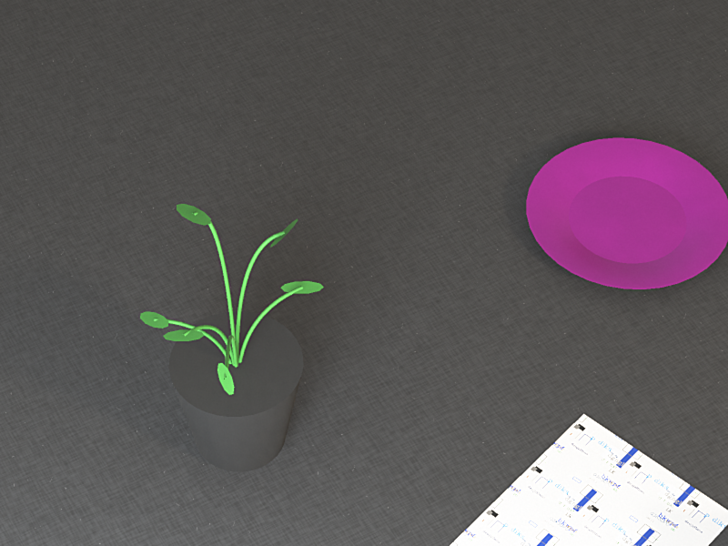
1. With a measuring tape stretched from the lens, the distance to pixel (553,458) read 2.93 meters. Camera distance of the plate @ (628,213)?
3.23 meters
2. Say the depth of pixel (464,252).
3.18 meters
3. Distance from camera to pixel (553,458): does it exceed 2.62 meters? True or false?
true
